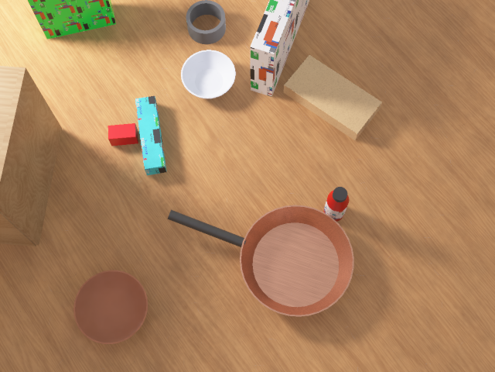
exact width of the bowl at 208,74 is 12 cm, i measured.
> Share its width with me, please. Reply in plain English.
The width of the bowl at 208,74 is 12 cm.
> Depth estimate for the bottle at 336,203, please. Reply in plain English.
The bottle at 336,203 is at a depth of 141 cm.
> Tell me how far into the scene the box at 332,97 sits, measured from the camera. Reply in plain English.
The box at 332,97 is at a depth of 156 cm.
